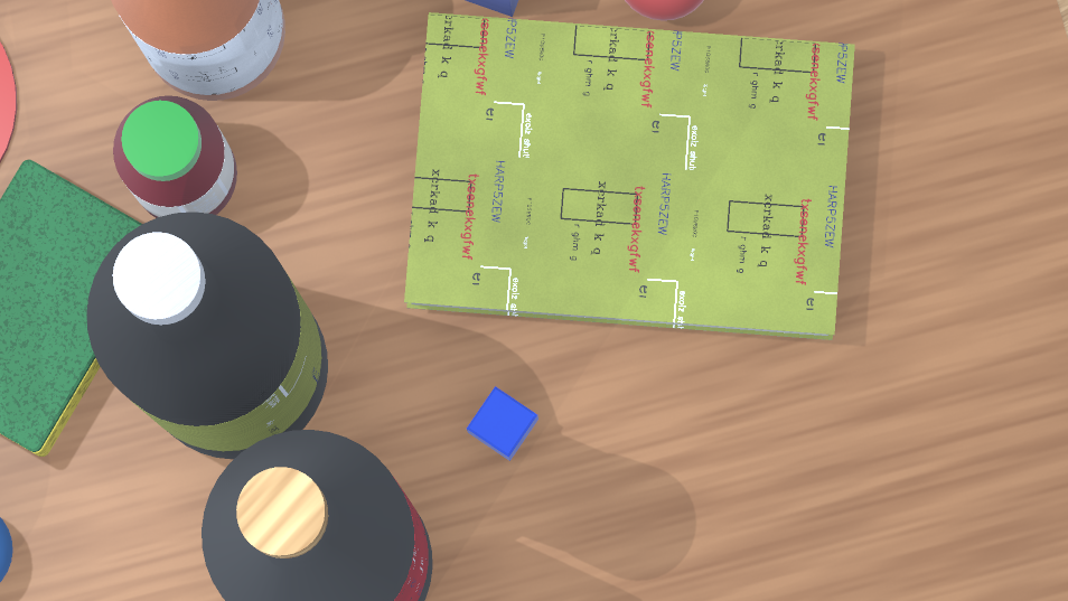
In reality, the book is 0.12 meters wide.
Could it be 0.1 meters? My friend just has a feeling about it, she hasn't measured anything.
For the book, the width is 0.12 meters.
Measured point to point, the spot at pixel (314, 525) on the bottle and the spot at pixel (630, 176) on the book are 0.34 meters apart.
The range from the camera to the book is 1.8 meters.
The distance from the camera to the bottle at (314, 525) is 1.5 meters.
